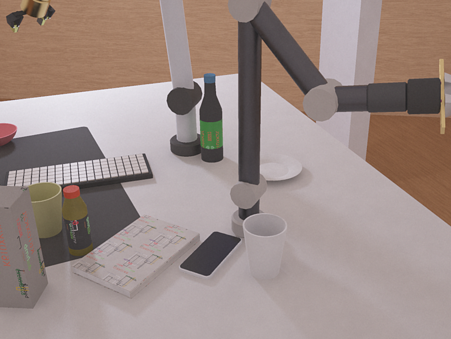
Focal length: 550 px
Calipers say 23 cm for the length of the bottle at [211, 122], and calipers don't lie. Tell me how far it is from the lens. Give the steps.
Actual span ≈ 23.0 cm, as given
Endpoints: (209, 73), (212, 162)
Apparent span = √((212 - 209)² + (162 - 73)²) = 89 px
Distance from the camera = focal length · actual span / apparent span = 550 · 23.0 / 89 = 142.1 cm
